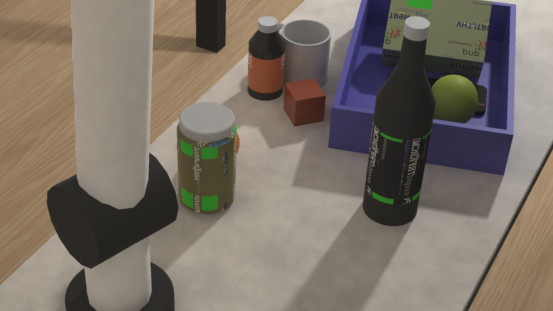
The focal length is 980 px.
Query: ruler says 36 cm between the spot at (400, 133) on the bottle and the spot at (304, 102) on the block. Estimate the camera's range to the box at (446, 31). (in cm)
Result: 210.3 cm
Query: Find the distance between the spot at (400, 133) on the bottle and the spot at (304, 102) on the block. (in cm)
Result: 36 cm
